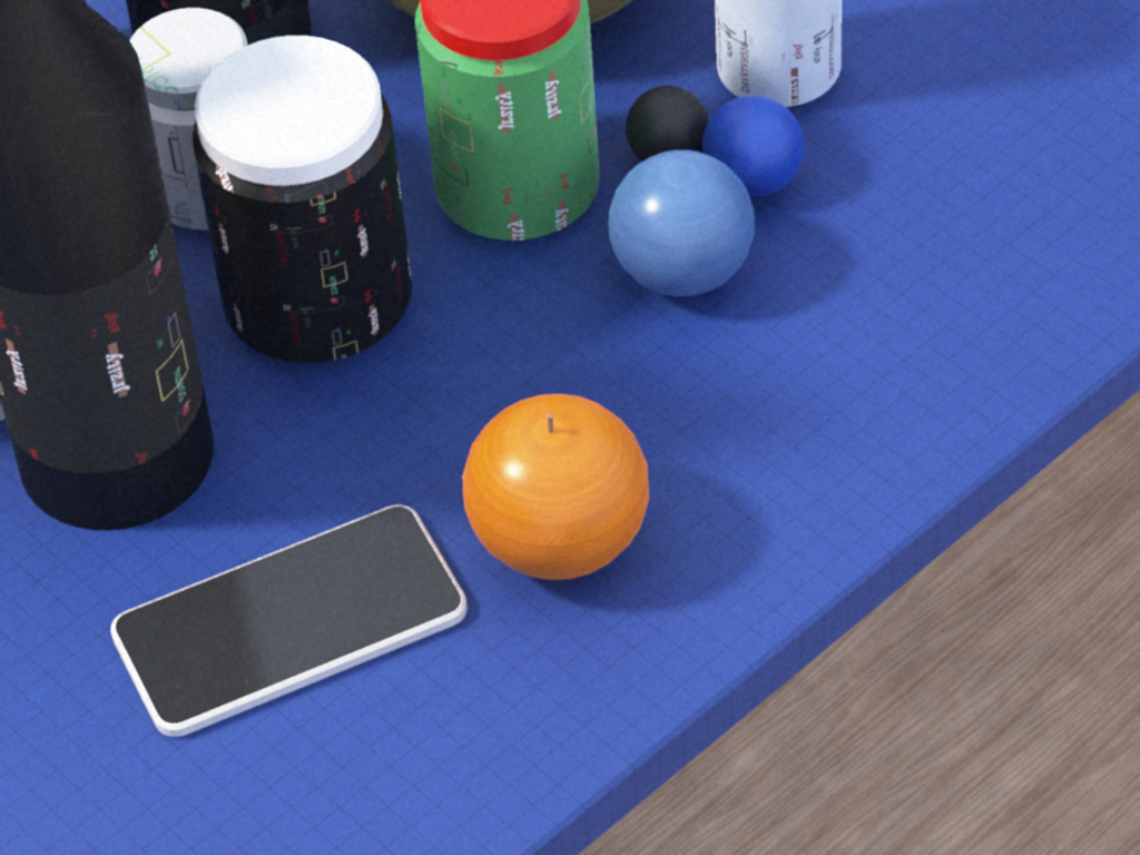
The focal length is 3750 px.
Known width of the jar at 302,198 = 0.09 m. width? 0.09 m
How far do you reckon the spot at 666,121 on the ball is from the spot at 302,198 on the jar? 0.22 m
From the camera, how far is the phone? 1.68 m
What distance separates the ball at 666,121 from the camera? 1.83 m
